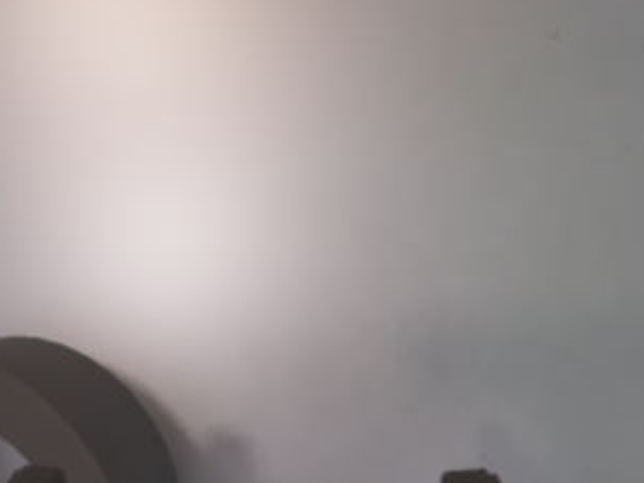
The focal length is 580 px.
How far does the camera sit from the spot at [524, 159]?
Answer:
Maybe 177 mm.
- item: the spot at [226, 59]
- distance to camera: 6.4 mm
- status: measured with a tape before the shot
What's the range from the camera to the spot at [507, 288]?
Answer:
Looks like 173 mm.
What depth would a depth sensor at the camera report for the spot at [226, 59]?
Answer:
About 179 mm, going by the photo. Is 6.4 mm a typo?
